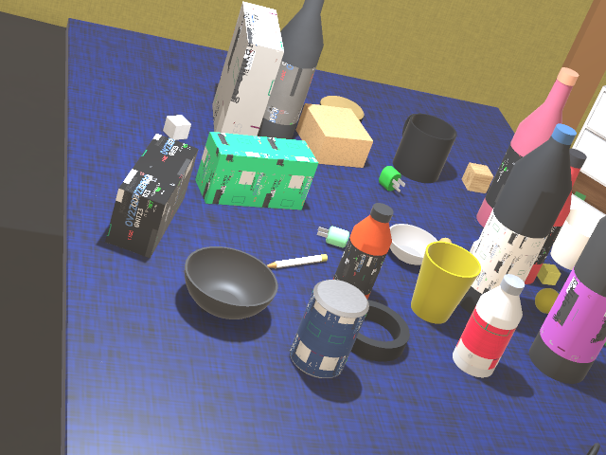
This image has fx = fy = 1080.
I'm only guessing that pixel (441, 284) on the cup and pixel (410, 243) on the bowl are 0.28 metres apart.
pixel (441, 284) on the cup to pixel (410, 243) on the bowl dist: 0.21 metres
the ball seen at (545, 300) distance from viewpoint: 1.67 metres
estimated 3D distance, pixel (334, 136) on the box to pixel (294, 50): 0.16 metres
